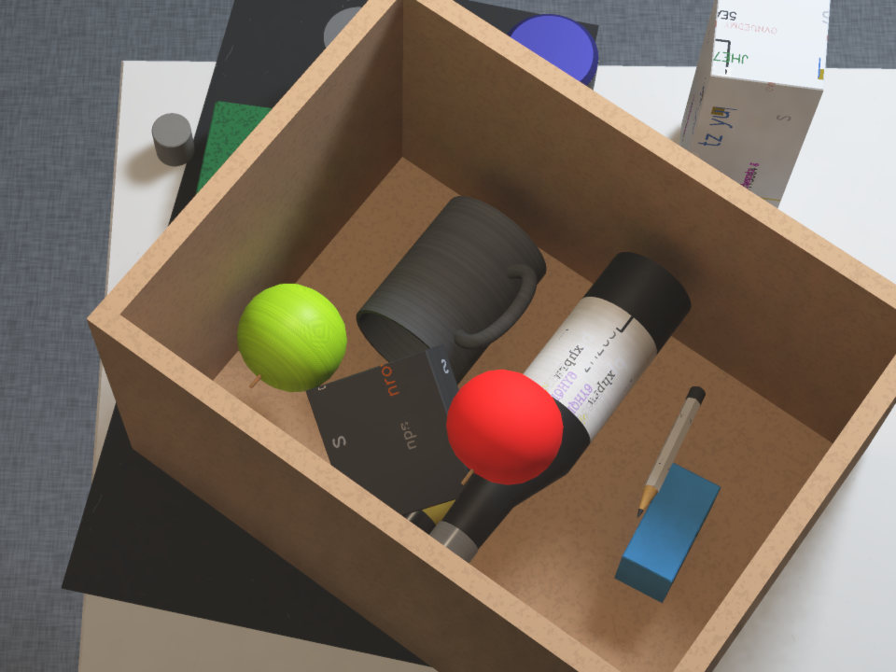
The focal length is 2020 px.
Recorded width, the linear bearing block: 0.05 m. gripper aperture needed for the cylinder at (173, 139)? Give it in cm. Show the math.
Depth ~ 142.1 cm
Edge pixels: (154, 143), (191, 136)
Size in the image = sqrt((191 - 154)**2 + (143 - 136)**2) = 38 px
Real size = depth * size in the image / focal length = 142.1 * 38 / 2020 = 2.7 cm
